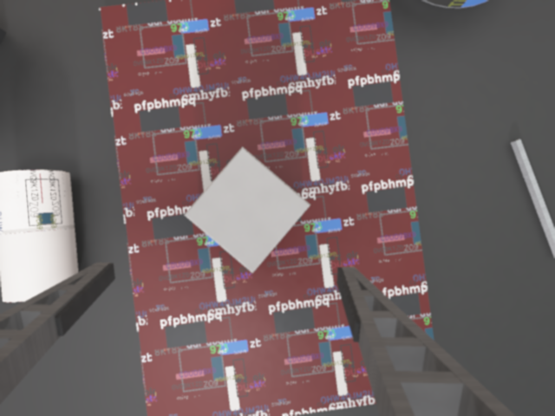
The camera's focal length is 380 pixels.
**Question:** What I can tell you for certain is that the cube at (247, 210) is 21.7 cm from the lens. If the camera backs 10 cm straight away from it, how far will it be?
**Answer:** 31.7 cm

